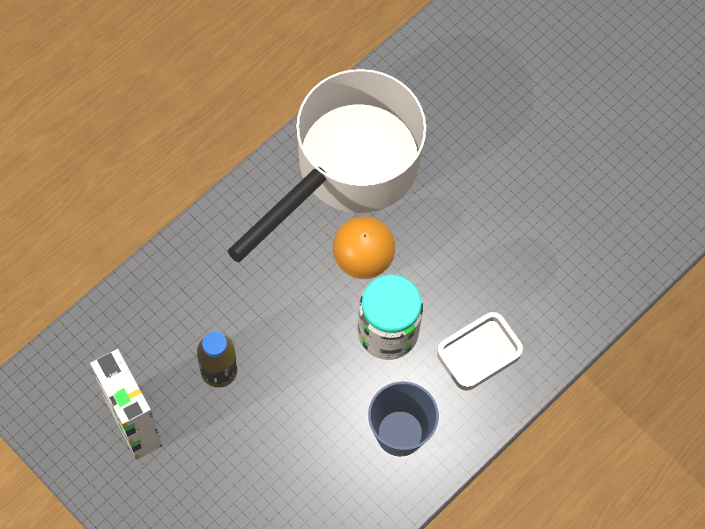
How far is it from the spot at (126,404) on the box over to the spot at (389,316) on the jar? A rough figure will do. It comes to 0.3 m.
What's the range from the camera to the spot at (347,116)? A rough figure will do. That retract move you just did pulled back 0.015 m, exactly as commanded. Its depth is about 2.3 m.
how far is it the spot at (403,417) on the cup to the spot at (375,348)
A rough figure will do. It's about 0.1 m.
